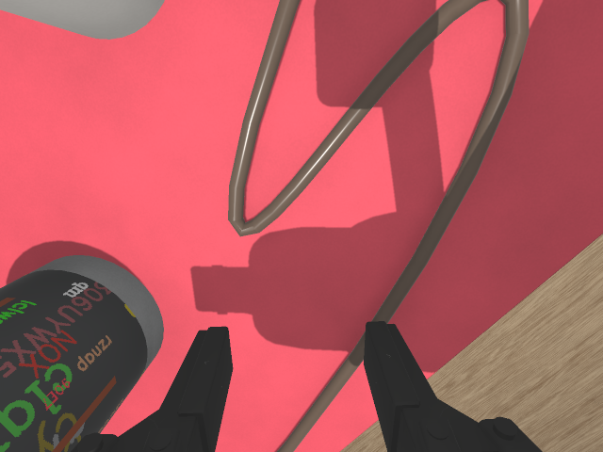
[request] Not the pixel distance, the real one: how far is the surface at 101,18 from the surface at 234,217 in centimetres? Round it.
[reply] 7
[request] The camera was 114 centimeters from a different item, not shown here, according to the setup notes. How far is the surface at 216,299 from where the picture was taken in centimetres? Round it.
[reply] 15
